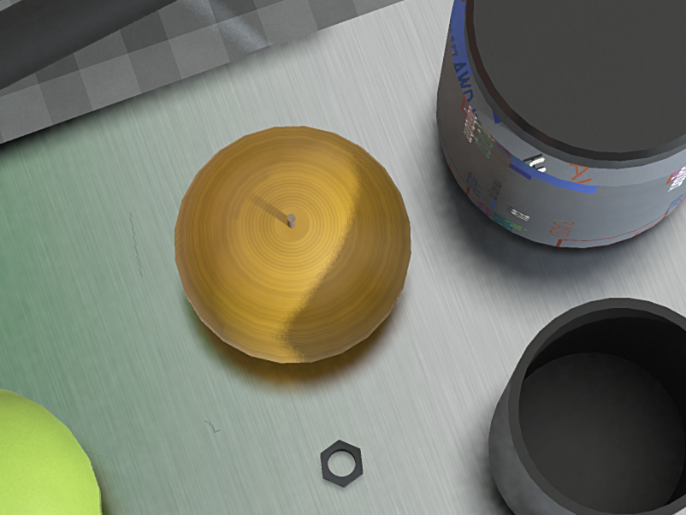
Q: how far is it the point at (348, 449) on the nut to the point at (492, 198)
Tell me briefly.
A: Around 0.092 m.
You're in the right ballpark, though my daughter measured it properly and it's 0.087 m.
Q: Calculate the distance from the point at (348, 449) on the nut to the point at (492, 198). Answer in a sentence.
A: No need to estimate: it's 0.087 m.
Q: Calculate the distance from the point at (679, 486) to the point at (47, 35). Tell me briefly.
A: Straight line: 0.227 m.
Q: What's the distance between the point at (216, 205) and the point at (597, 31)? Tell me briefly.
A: Straight line: 0.125 m.
